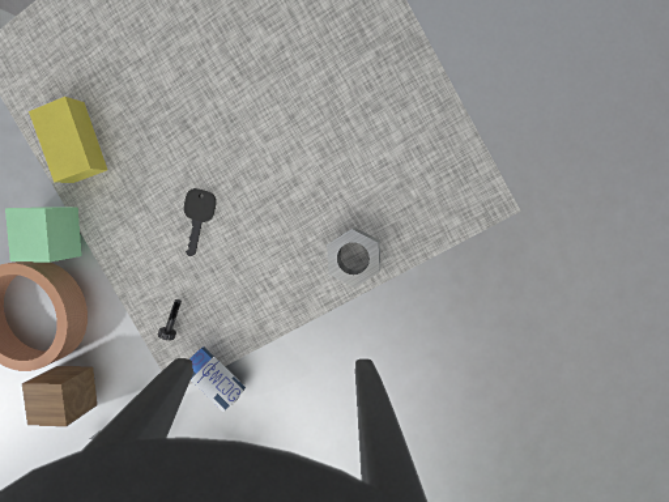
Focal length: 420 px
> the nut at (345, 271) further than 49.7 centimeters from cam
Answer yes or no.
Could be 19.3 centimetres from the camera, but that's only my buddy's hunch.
No
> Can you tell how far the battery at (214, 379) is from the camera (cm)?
34.2 centimeters, roughly.
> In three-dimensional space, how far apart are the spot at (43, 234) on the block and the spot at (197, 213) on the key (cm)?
It comes to 12 centimeters.
